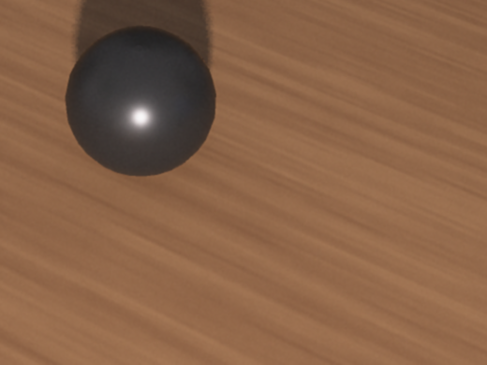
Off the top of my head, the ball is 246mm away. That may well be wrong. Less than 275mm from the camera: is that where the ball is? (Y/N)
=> N
